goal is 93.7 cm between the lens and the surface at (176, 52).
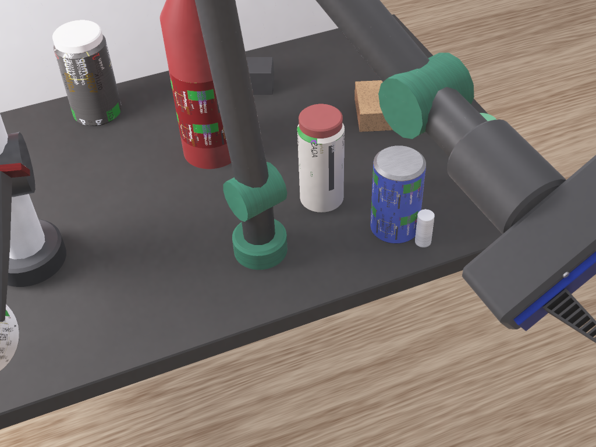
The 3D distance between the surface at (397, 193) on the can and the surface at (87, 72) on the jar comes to 51.5 cm.
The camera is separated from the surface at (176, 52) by 104.2 cm.
